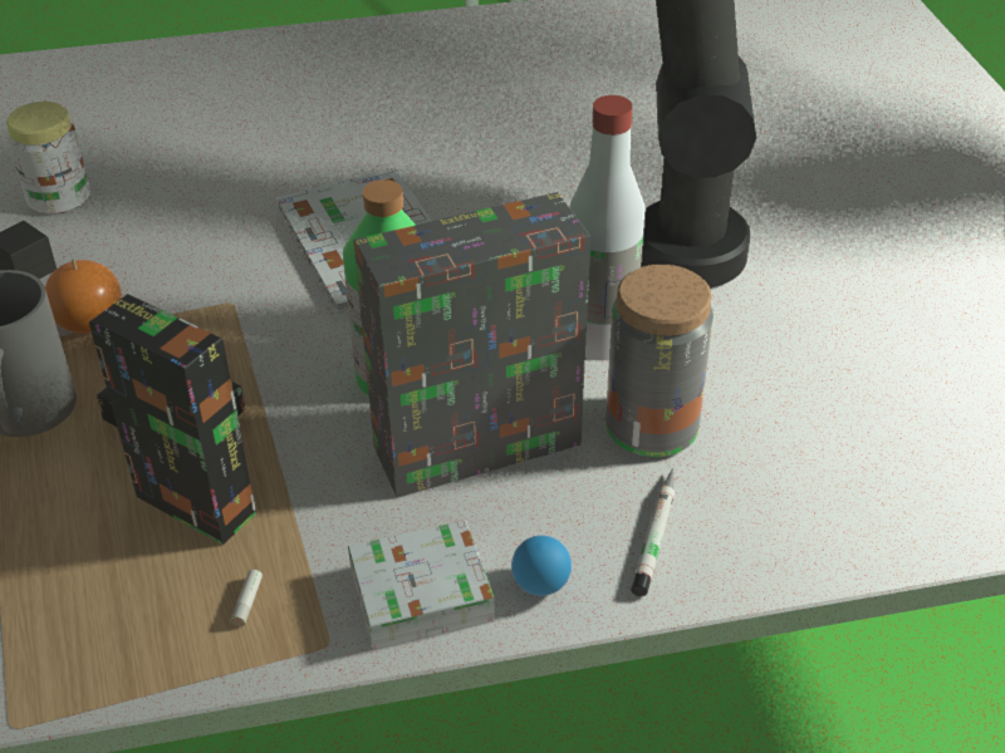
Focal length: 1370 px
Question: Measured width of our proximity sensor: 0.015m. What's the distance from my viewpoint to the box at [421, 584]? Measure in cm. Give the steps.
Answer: Actual size ≈ 8.8 cm
Edge pixels: (359, 598), (482, 568)
Size in pixels = √((482 − 359)² + (598 − 568)²) = 127 px
Depth = focal length × actual size / size in pixels = 1370 × 8.8 / 127 = 94.9 cm
